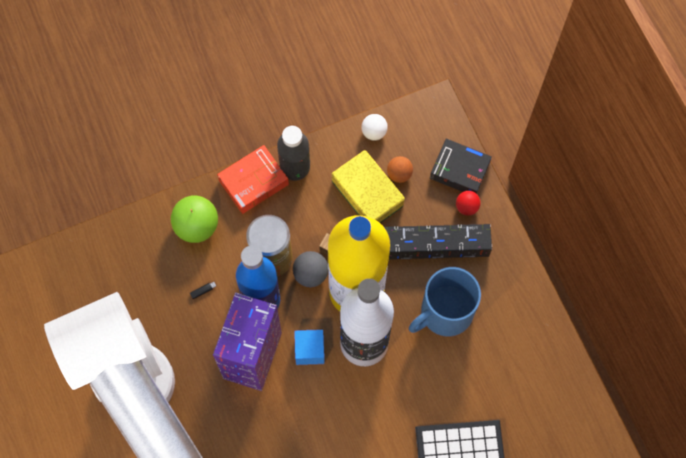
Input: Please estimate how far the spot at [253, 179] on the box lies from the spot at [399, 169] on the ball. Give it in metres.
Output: 0.24 m.
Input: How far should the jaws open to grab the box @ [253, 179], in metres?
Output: 0.09 m.
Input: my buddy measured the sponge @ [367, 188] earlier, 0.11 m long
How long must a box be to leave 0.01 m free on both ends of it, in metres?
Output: 0.13 m.
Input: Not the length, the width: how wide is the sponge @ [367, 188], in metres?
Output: 0.07 m.
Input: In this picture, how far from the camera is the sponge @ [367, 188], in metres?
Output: 1.9 m.
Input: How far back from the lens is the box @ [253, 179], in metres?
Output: 1.91 m.
